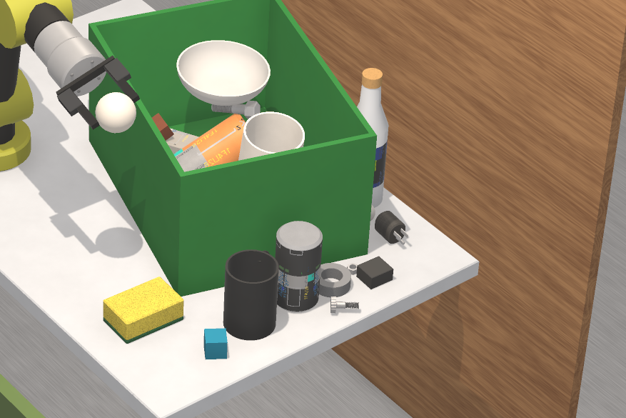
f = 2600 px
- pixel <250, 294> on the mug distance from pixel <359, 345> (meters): 1.06
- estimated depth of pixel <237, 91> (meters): 3.94
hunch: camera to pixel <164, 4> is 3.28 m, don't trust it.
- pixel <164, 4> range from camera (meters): 5.63
